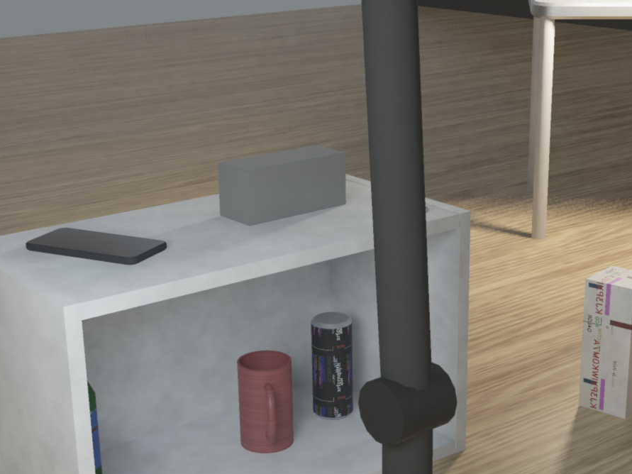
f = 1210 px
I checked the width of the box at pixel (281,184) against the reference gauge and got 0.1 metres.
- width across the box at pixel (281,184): 0.1 metres
